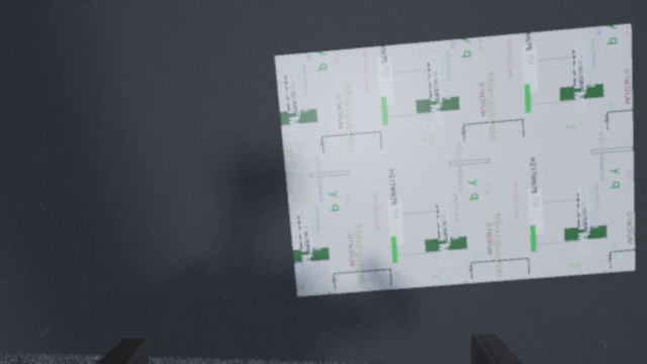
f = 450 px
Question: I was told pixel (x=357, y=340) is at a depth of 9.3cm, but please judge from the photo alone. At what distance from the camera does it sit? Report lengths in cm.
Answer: 40.6cm or so.

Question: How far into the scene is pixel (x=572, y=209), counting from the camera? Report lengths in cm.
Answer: 39.1cm.

